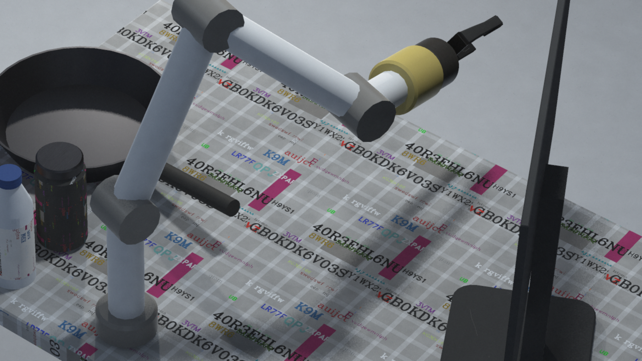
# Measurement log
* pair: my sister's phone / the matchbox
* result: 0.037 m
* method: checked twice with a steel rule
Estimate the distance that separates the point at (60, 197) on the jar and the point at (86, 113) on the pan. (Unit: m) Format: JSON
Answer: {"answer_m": 0.28}
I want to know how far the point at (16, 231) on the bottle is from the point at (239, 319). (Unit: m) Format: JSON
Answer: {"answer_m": 0.28}
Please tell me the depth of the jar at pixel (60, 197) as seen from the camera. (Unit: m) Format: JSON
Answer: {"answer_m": 3.02}
